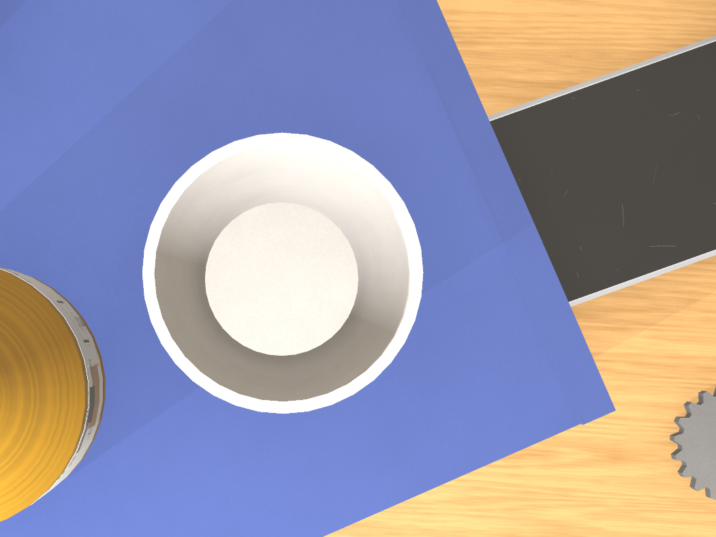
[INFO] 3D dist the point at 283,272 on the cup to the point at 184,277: 52 mm.
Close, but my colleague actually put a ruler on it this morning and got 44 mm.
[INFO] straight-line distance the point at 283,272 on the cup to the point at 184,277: 44 mm.
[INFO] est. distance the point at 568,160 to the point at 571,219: 18 mm.
